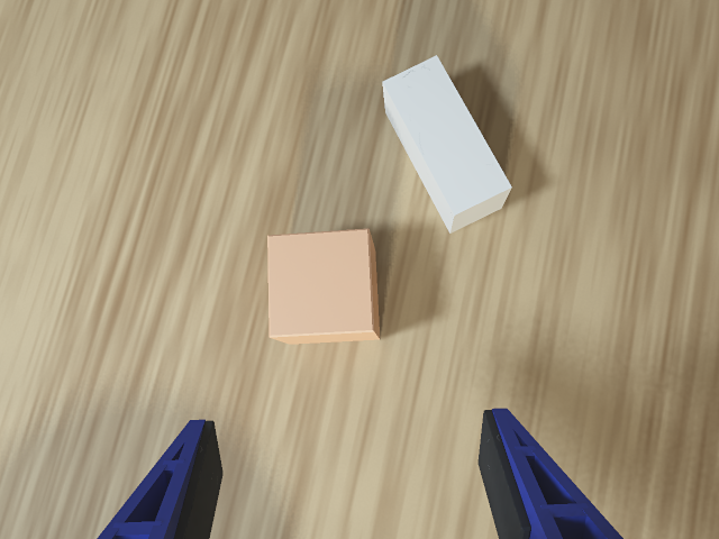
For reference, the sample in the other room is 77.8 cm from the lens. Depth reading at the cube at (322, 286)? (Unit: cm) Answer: 21.6 cm
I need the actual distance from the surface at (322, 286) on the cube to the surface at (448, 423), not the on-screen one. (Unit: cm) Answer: 7.8 cm
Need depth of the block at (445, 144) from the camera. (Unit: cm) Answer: 23.3 cm
